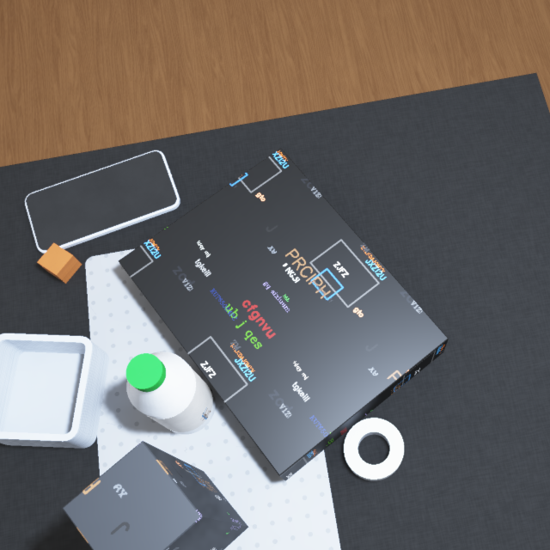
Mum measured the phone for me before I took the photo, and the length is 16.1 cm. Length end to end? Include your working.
True size ≈ 16.1 cm (your figure)
There's nothing to calculate: the length is 16.1 cm.
